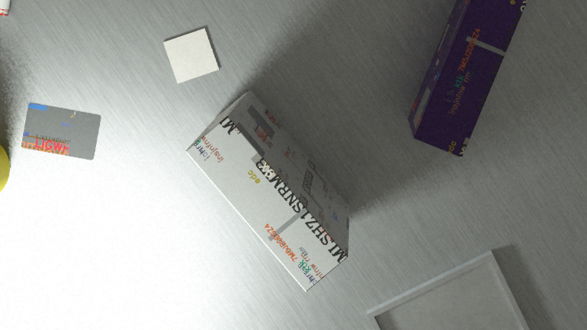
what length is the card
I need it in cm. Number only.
9
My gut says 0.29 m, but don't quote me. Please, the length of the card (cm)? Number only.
9
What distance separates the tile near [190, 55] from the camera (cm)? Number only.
163
